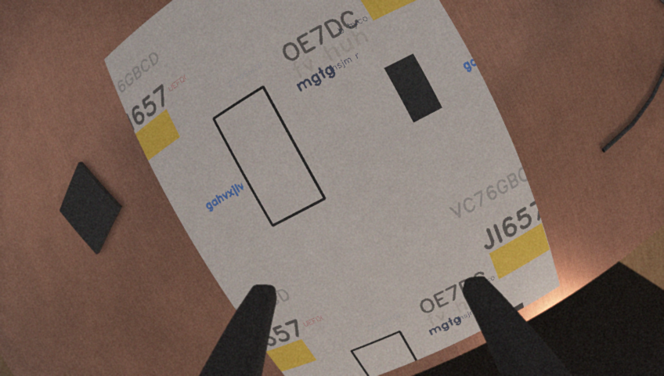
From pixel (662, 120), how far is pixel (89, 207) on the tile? Around 0.44 meters, point to point.
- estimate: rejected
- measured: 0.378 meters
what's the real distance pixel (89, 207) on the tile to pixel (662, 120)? 0.378 meters
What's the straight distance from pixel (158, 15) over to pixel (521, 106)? Straight line: 0.205 meters.
